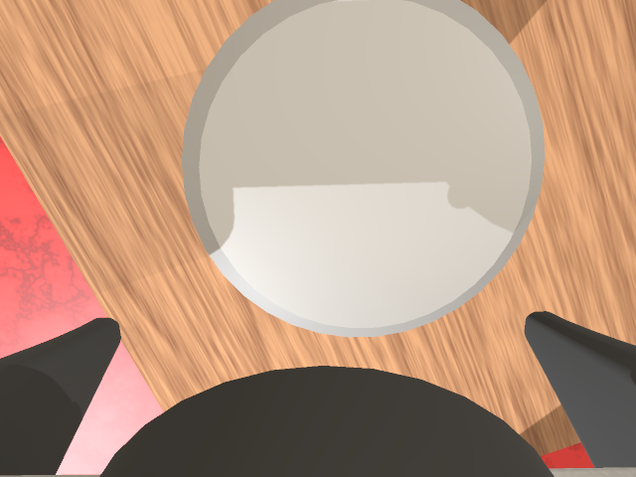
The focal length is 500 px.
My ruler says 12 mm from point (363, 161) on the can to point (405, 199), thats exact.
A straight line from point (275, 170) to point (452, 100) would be 38 mm long.
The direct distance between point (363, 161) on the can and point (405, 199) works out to 12 mm.
